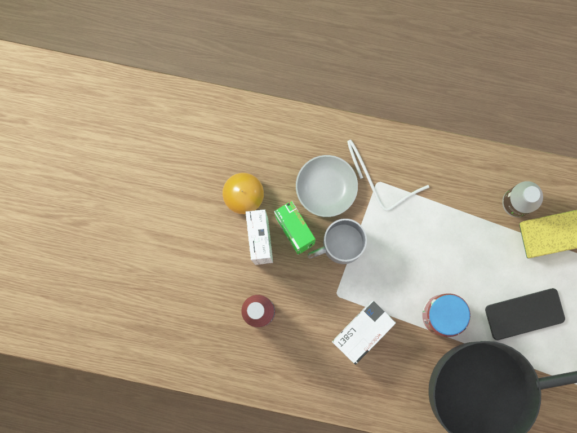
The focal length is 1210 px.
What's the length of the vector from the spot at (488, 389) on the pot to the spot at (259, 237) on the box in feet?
1.8 ft

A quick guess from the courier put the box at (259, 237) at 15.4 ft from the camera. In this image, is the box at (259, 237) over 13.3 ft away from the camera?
No

